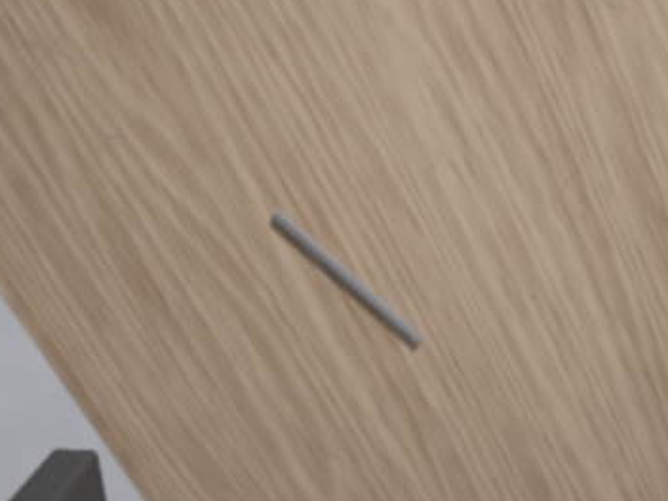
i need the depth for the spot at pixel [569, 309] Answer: 243 mm
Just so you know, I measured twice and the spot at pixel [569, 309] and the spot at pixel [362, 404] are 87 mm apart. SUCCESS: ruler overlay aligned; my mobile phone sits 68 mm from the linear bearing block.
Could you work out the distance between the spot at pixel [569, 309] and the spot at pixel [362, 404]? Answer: 87 mm
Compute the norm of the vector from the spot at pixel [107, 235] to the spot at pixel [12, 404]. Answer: 85 mm
